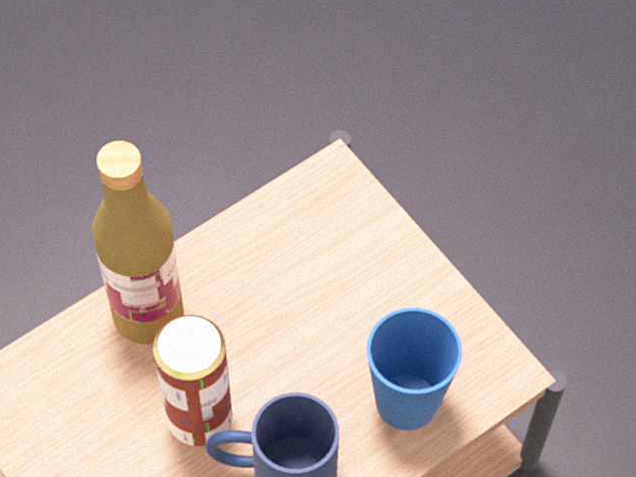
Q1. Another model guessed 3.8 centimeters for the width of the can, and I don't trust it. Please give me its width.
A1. 5.2 centimeters.

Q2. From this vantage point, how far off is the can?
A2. 113.7 centimeters.

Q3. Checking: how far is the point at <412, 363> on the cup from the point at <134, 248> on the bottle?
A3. 25.2 centimeters.

